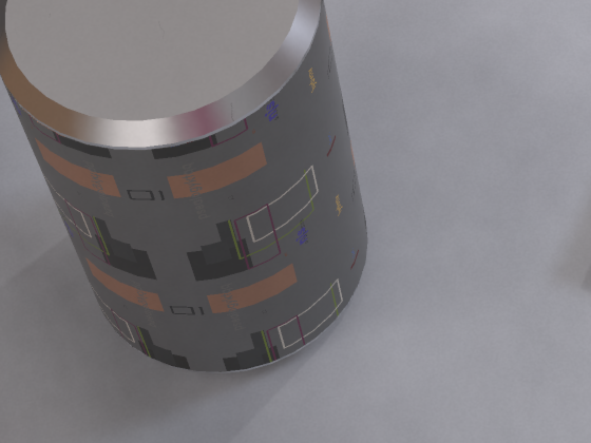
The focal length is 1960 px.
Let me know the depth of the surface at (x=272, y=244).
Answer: Around 45.8 cm.
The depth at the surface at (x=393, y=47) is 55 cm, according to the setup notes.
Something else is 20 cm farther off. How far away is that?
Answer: 75 cm.
